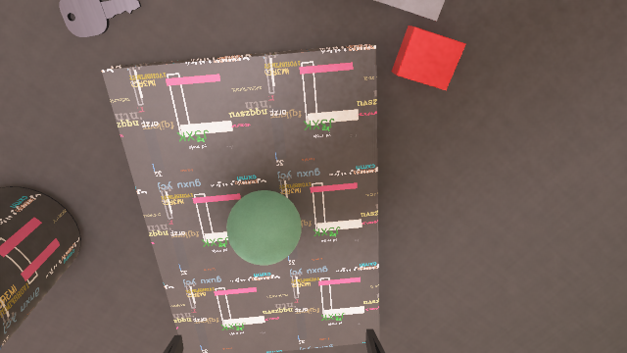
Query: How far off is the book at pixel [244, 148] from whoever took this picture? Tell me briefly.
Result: 23.2 cm or so.
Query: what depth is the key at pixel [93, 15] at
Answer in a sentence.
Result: The camera is 20.8 cm from the key at pixel [93, 15].
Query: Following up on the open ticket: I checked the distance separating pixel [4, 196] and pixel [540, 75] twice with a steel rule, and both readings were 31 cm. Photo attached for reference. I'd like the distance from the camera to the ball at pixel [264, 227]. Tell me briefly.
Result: 20 cm.
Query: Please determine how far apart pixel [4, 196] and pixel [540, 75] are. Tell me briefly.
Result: 31 cm
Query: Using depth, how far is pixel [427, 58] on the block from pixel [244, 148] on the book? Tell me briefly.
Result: 11 cm
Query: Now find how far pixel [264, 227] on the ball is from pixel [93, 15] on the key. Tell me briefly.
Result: 13.7 cm
